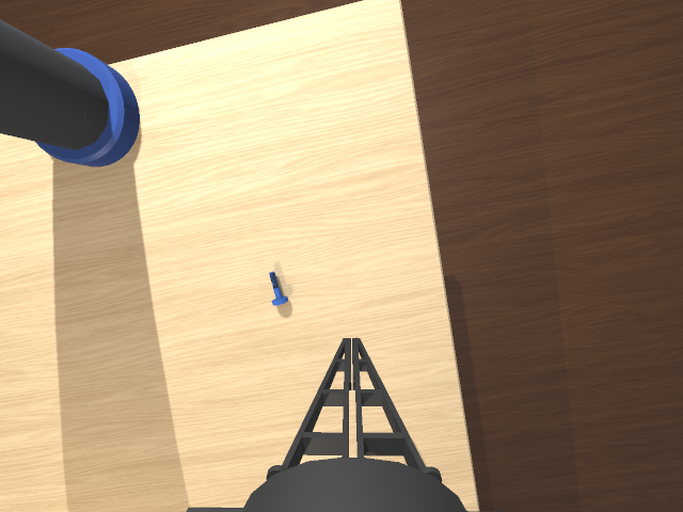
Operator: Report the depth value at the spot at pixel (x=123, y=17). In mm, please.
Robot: 863 millimetres
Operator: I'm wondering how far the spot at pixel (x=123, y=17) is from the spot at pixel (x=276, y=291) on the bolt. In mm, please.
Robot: 1146 millimetres
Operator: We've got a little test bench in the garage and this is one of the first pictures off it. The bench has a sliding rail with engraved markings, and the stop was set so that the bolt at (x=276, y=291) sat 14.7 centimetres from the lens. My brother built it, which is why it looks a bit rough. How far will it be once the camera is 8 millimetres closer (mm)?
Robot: 139 millimetres
